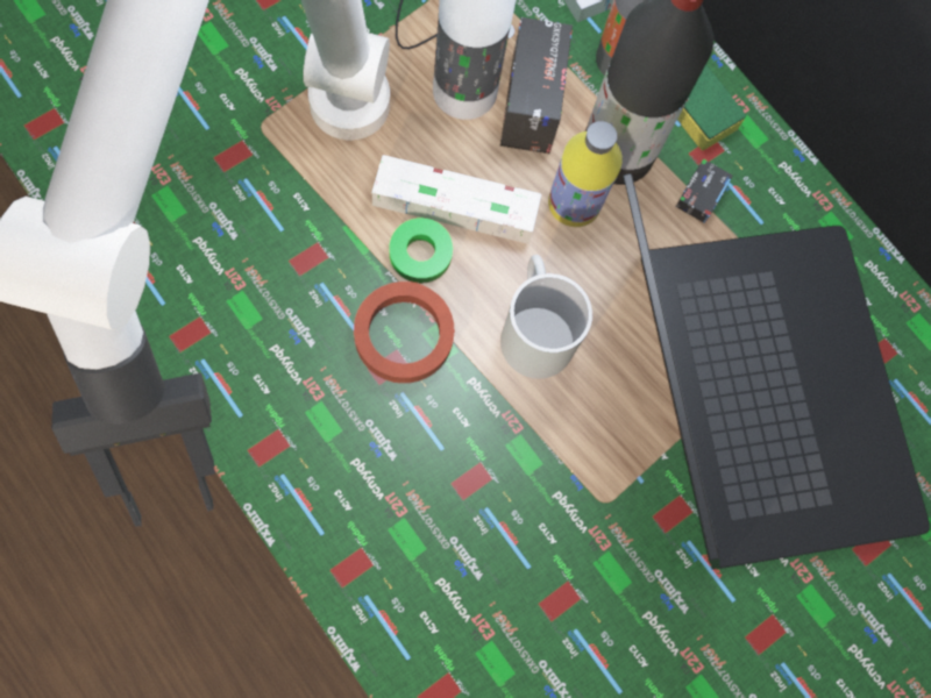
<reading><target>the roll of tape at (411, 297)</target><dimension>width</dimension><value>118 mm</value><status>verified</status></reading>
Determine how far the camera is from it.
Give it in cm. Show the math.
Actual size = 11.8 cm (given)
Opposite edges: (354, 332), (454, 332)
Size in pixels = 454 - 354 = 100 px
Focal length: about 1060 px
Depth = focal length * actual size / size in pixels = 1060 * 11.8 / 100 = 125.1 cm
